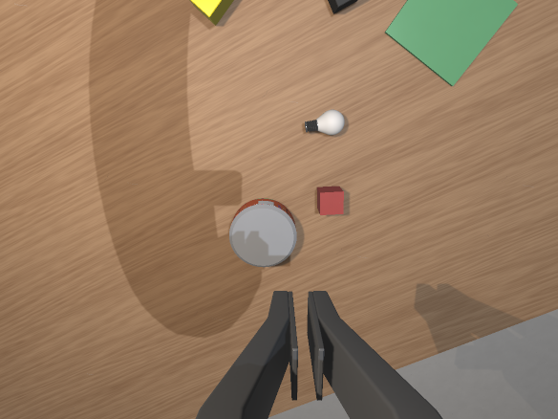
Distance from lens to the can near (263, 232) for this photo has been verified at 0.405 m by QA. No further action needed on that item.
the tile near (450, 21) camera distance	0.365 m.
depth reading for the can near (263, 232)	0.405 m.
